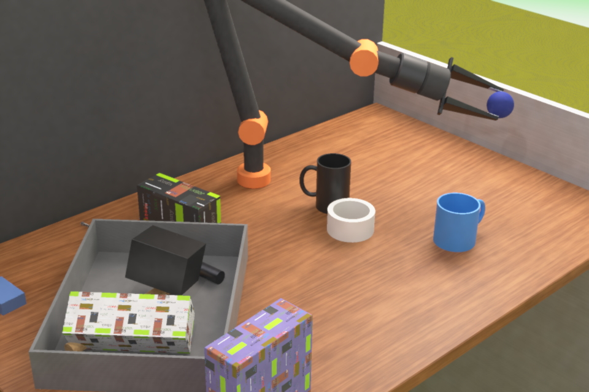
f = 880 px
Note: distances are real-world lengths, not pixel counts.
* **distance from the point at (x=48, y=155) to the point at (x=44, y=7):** 1ft
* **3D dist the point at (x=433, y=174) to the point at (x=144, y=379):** 3.1ft
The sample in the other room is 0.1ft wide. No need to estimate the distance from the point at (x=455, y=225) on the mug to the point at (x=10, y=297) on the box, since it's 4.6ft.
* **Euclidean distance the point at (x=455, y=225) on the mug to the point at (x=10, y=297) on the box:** 4.6ft
